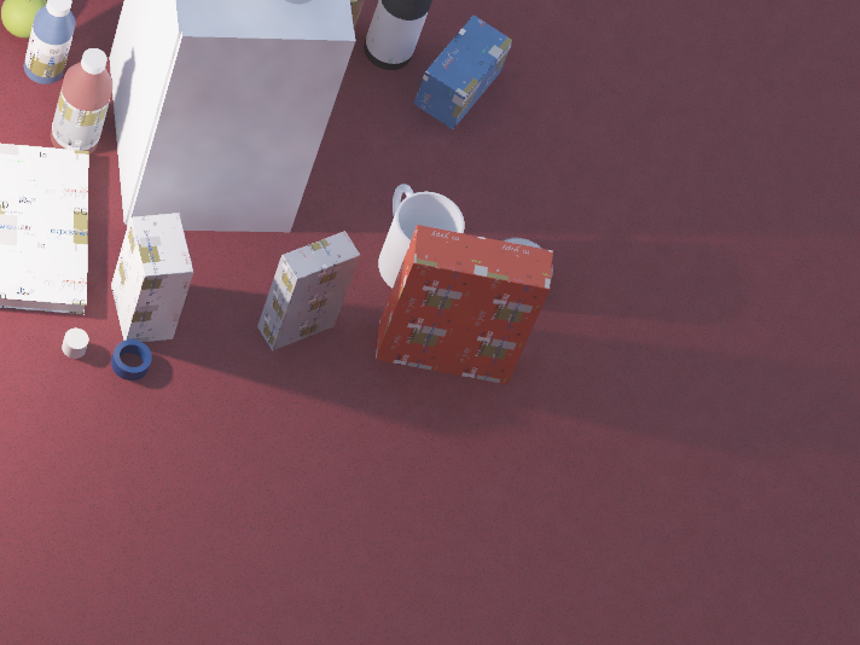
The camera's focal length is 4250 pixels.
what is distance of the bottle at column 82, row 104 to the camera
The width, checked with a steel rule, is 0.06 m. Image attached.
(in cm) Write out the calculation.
Physical span ≈ 6.0 cm (as stated)
Edges: (61, 94), (108, 106)
Span in the image = √((108 - 61)² + (106 - 94)²) = 49 px
Depth = focal length × physical span / span in the image = 4250 × 6.0 / 49 = 520.4 cm
